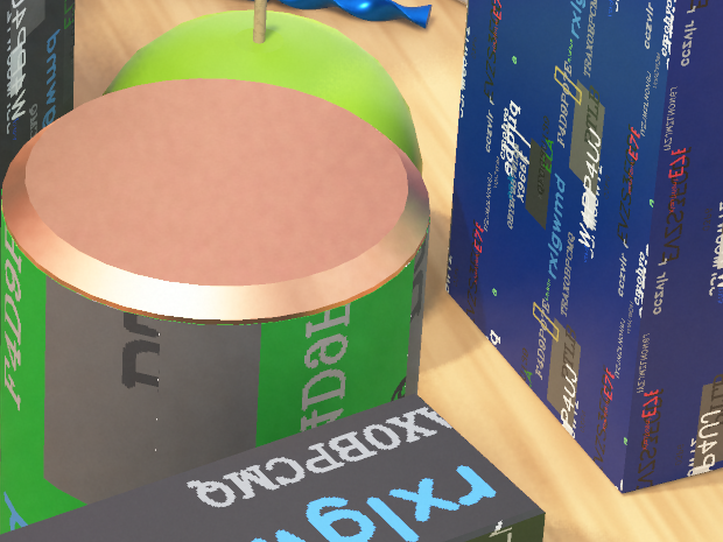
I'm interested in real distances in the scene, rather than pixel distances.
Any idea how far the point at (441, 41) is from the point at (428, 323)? 0.115m
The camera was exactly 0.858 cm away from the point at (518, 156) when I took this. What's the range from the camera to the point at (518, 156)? Roughly 0.858m. The 0.858 cm figure must have the wrong number or unit.
